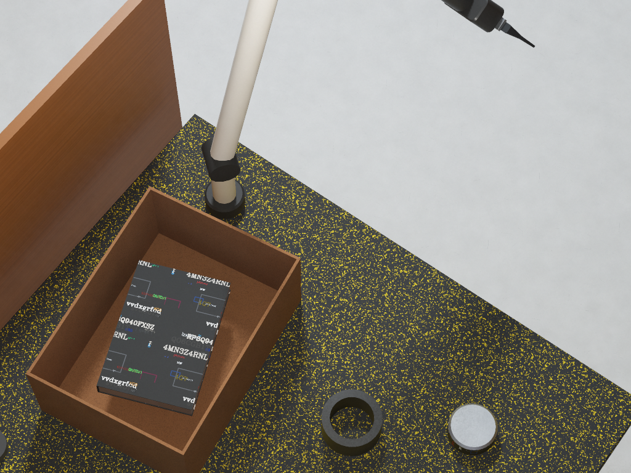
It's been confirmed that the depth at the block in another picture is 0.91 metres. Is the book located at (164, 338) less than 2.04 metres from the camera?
No.

